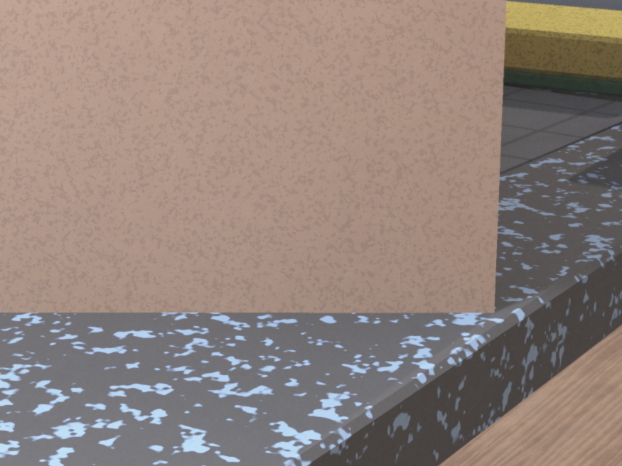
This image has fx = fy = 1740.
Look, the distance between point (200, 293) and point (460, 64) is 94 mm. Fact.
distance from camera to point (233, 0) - 452 mm
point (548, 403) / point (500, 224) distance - 2308 mm
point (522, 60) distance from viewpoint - 755 mm
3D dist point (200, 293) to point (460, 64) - 94 mm
